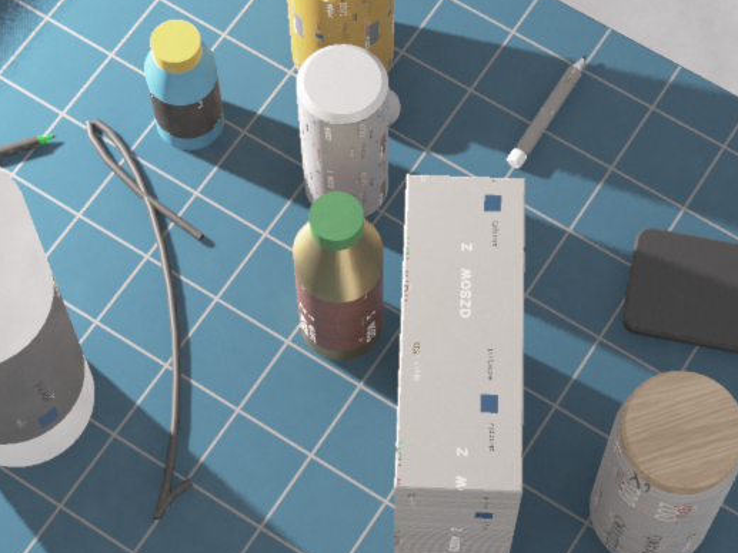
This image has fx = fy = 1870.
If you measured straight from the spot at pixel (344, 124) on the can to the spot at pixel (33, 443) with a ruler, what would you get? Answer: 259 mm
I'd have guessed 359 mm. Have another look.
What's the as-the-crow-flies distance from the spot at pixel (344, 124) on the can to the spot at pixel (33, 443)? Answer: Estimated: 259 mm.
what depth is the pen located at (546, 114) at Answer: About 1207 mm.
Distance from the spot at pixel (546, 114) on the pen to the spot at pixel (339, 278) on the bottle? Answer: approx 232 mm
